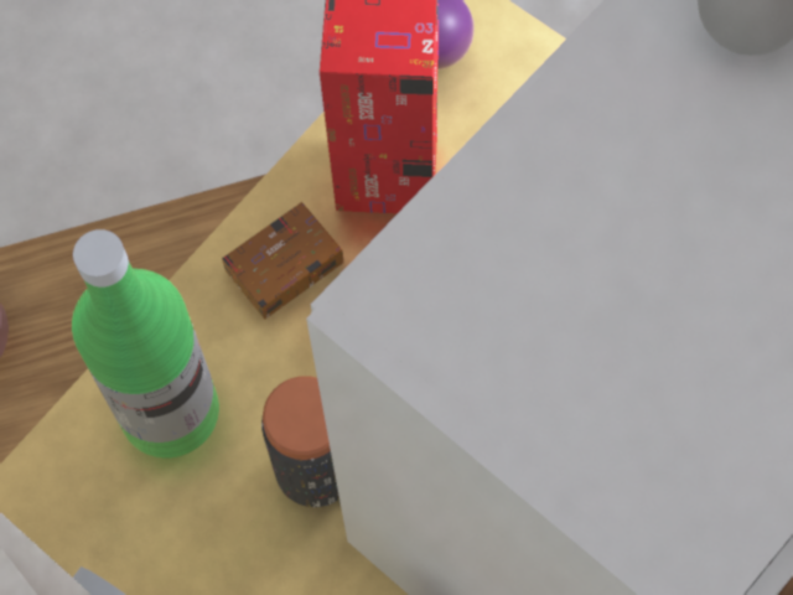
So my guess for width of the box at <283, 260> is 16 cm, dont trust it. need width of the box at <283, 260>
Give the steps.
Depth ≈ 133.0 cm
Edges: (242, 289), (325, 229)
Size in the image = √((325 − 242)² + (289 − 229)²) = 102 px
Focal length ≈ 1740 px
True size = depth × size in the image ÷ focal length = 133.0 × 102 ÷ 1740 = 7.8 cm
